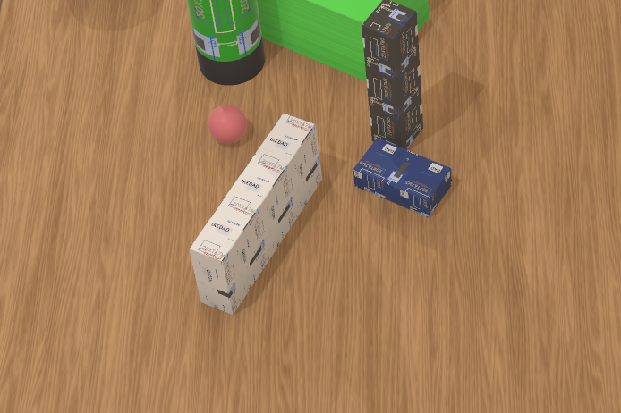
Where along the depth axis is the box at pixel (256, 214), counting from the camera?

about 187 cm

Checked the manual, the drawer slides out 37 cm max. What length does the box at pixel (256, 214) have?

about 21 cm

